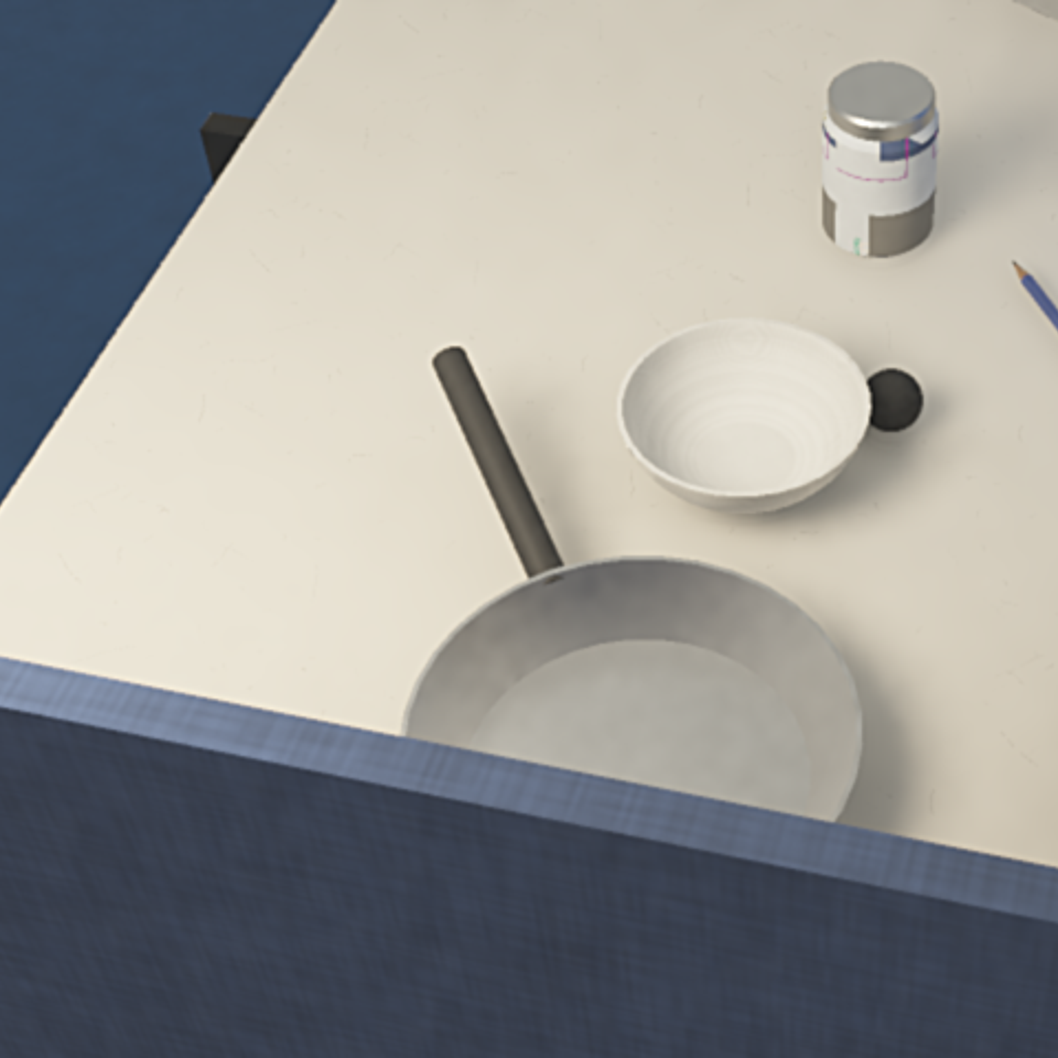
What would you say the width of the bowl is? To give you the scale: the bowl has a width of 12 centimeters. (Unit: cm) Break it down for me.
Physical span ~ 12.0 cm, as given
Answer: 12.0 cm
